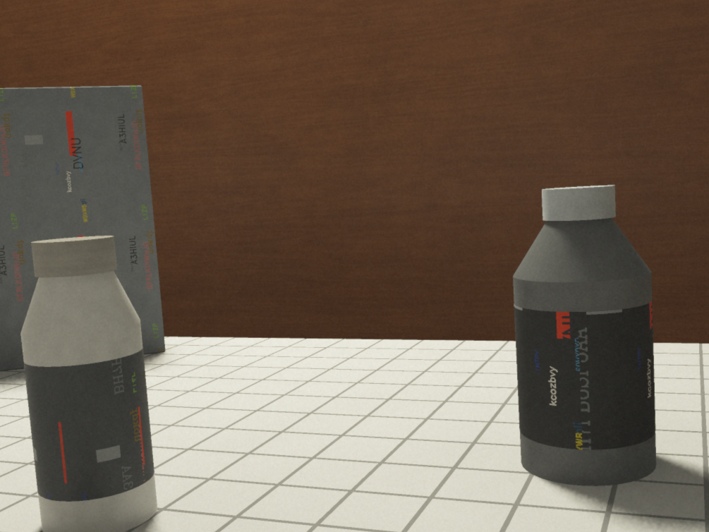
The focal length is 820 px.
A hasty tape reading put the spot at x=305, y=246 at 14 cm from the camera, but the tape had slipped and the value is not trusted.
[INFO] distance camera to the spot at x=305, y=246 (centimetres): 98
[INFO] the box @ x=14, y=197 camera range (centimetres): 63
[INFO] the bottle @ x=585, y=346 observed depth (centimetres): 32
